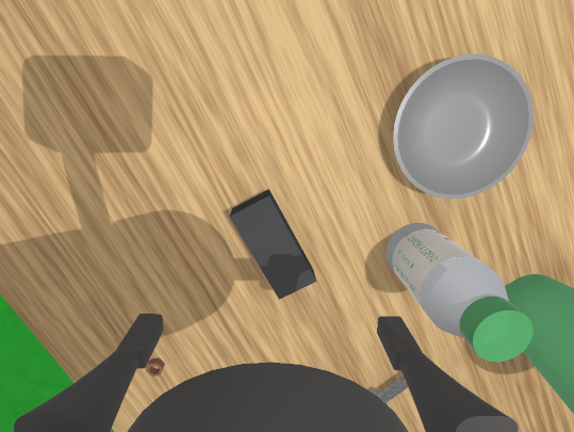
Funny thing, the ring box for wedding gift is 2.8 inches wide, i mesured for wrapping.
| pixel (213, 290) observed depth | 11.2 inches. |
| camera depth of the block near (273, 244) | 10 inches. |
